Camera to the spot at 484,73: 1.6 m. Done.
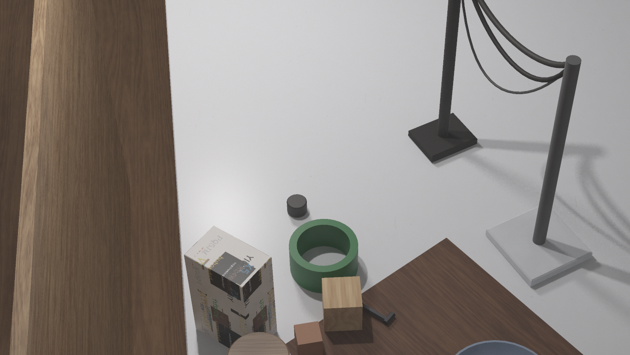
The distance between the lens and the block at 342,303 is 1.52 m.
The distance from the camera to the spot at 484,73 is 1.6 m.
